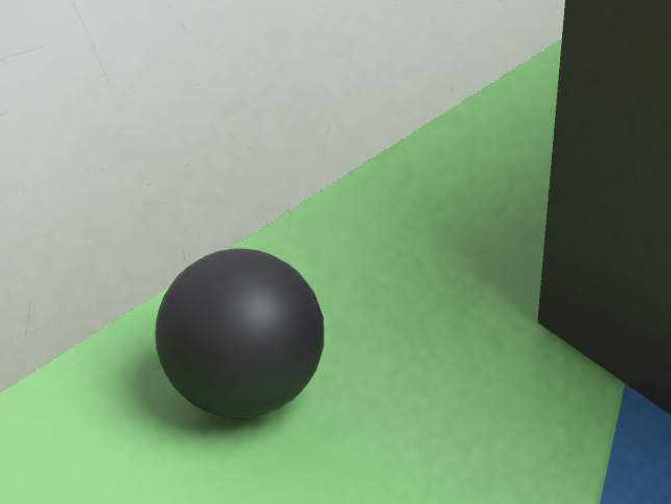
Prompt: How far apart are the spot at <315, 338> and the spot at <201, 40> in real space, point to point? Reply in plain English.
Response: Straight-line distance, the spot at <315, 338> to the spot at <201, 40>: 49.4 centimeters.

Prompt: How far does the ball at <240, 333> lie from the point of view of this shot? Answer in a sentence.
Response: The camera sees the ball at <240, 333> at a depth of 48.6 centimeters.

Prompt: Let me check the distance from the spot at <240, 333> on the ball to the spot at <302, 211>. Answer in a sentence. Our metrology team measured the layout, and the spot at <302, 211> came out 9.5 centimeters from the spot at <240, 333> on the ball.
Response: The direct distance between the spot at <240, 333> on the ball and the spot at <302, 211> works out to 9.5 centimeters.

